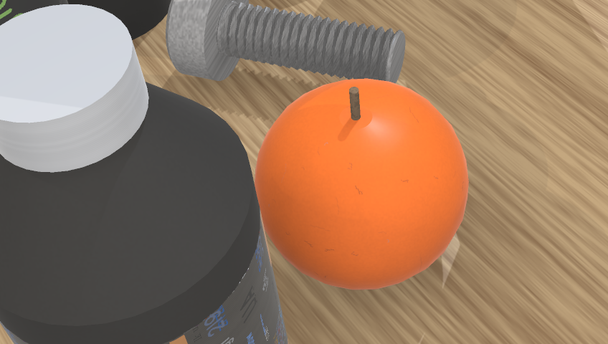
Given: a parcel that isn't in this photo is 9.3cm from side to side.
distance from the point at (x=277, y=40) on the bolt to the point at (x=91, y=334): 16.2cm
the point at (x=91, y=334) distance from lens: 17.7cm
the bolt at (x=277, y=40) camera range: 31.6cm
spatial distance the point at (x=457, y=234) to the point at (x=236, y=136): 11cm
